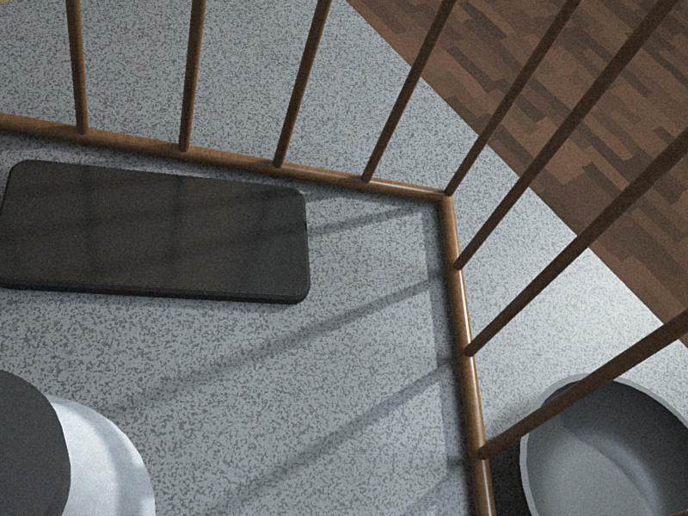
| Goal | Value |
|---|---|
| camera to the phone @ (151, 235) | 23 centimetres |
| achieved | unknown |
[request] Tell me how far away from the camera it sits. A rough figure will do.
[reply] 30 centimetres
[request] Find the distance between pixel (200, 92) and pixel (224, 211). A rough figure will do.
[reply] 9 centimetres
